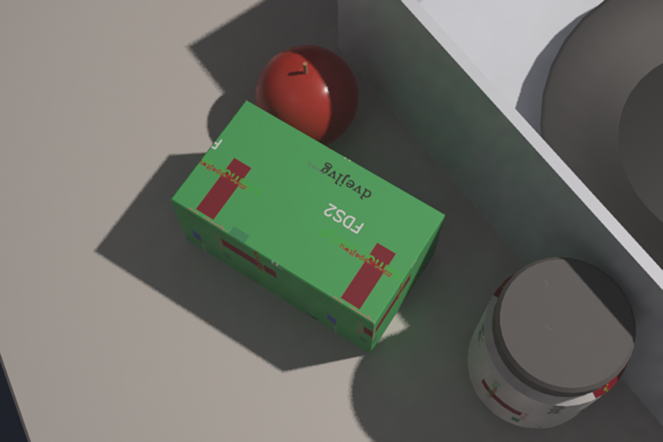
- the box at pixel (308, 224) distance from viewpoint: 52 cm.
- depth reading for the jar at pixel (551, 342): 46 cm.
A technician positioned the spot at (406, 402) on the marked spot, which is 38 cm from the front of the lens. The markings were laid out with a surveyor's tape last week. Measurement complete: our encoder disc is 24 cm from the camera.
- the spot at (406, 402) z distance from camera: 38 cm.
